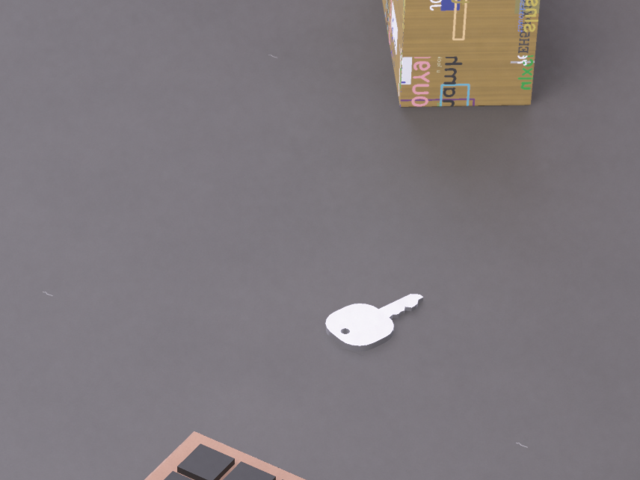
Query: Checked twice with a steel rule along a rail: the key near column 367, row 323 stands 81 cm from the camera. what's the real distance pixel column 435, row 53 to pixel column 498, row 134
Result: 4 cm
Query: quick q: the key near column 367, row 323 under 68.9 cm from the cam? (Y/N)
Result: N
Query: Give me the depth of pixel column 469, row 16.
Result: 90.4 cm
